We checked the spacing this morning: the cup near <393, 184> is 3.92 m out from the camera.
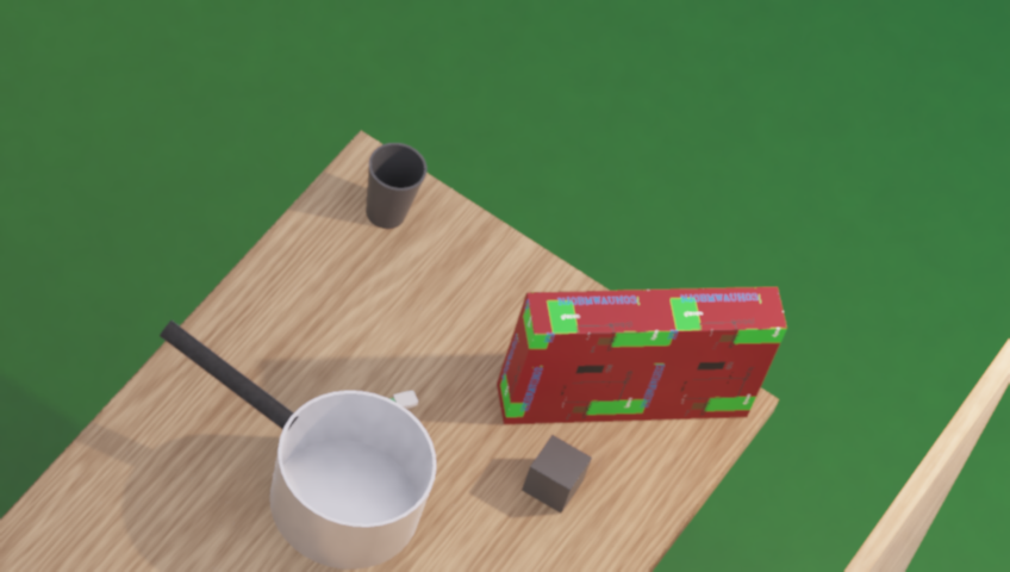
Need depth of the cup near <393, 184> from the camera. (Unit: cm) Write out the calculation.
Distance from the camera = 392.0 cm (given)
So the depth is 392.0 cm.
